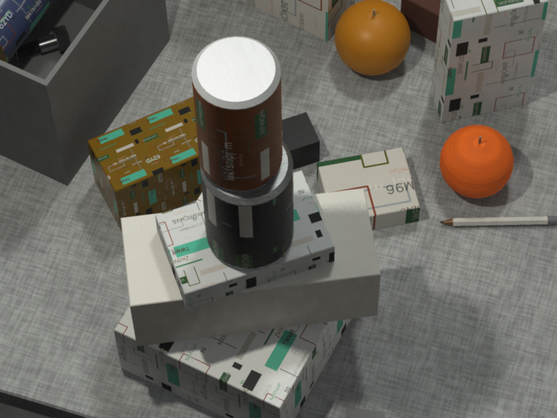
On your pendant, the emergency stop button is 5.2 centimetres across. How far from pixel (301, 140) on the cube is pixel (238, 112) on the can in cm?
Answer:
Roughly 43 centimetres.
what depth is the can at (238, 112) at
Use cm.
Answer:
Roughly 130 centimetres.
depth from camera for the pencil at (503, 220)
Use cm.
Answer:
Roughly 171 centimetres.
